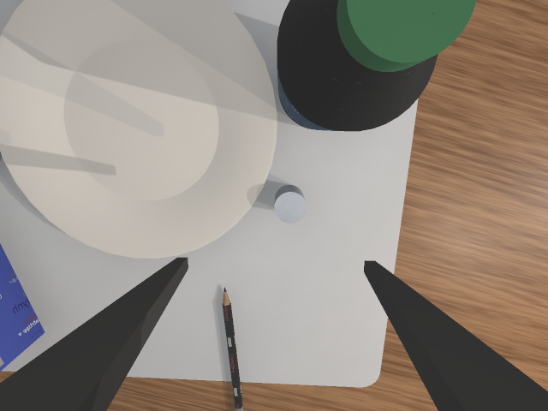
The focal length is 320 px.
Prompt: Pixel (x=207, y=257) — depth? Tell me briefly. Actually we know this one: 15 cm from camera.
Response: Depth: 15 cm.

